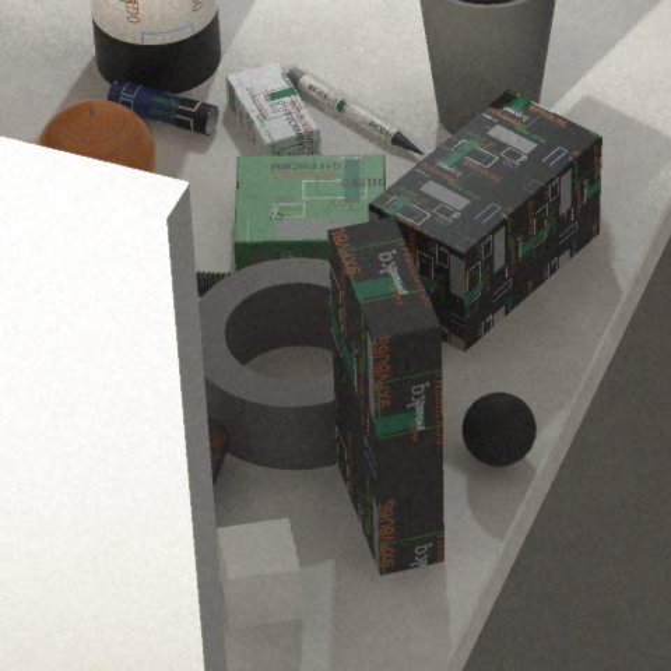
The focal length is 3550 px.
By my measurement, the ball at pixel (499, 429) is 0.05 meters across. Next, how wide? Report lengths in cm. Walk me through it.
Physical span = 5.0 cm, as given
No estimate is needed, so the answer is 5.0 cm.
